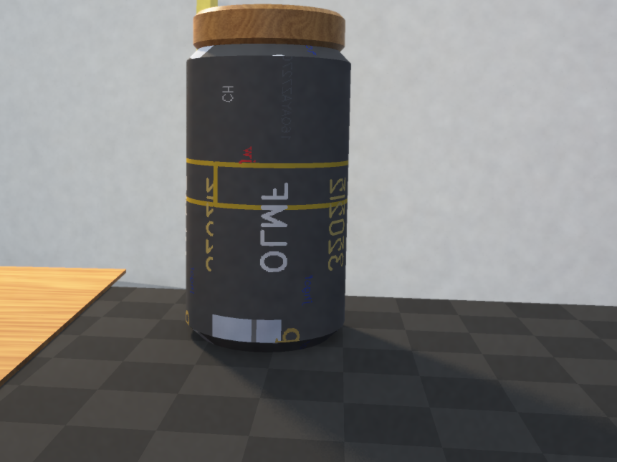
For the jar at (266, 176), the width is 6.7 centimeters.
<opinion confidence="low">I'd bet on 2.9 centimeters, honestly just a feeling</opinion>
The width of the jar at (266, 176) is 6.7 centimeters.
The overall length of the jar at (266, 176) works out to 13.7 centimeters.
